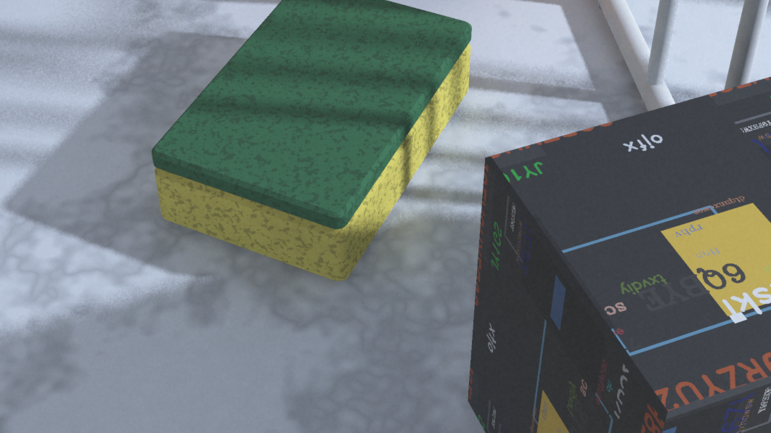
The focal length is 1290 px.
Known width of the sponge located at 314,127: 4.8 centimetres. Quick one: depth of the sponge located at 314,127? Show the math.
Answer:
Physical span ≈ 4.8 cm (given)
Opposite edges: (226, 63), (409, 180)
Span in pixels = √((409 − 226)² + (180 − 63)²) = 217 px
Distance from the camera = focal length × physical span ÷ span in pixels = 1290 × 4.8 ÷ 217 = 28.5 cm
